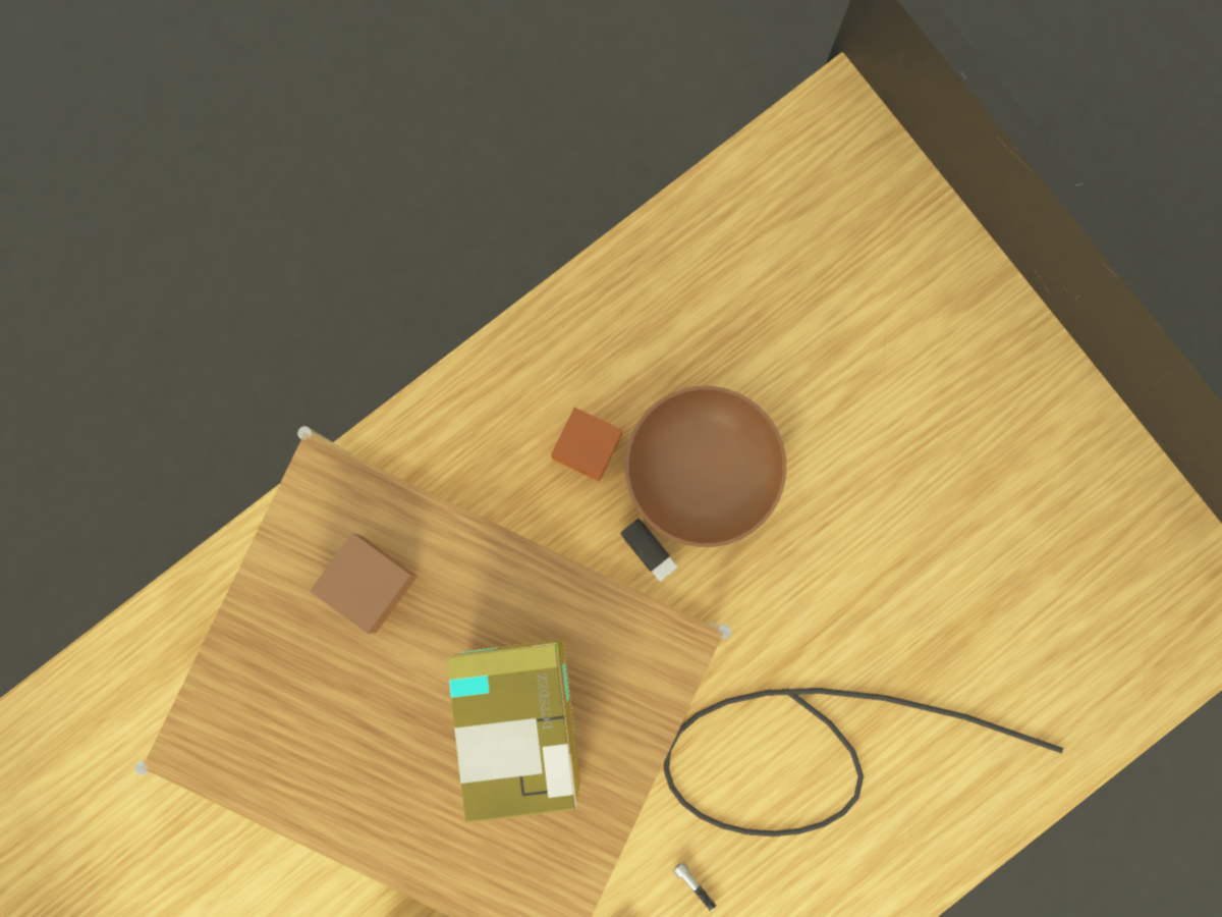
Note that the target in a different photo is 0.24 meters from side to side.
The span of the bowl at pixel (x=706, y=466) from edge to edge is 0.122 meters.
